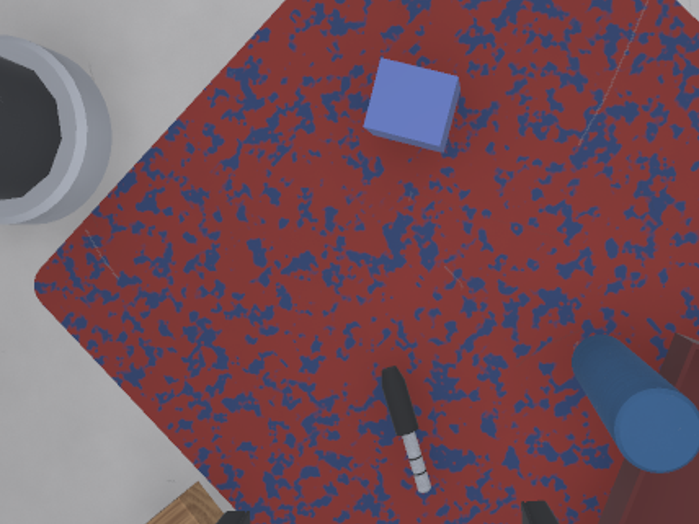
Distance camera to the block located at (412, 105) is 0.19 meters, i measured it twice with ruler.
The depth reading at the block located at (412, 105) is 0.19 meters.
